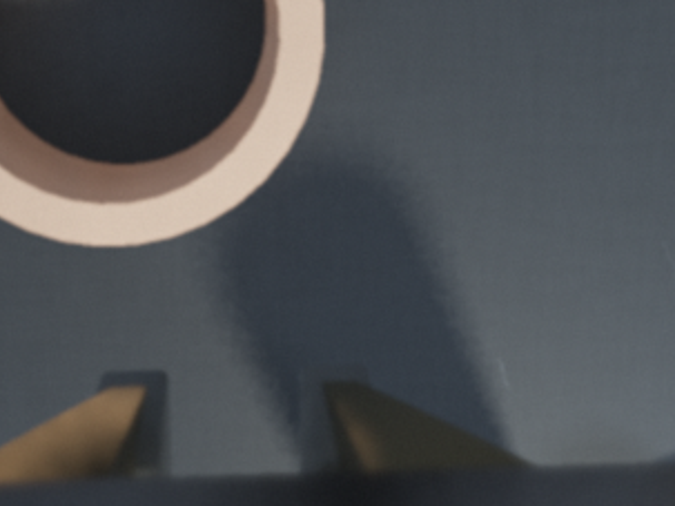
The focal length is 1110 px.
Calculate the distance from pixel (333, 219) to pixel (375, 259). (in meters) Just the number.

0.016

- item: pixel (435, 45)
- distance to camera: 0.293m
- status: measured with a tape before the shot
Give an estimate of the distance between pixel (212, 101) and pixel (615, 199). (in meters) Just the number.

0.113

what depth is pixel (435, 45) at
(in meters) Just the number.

0.293

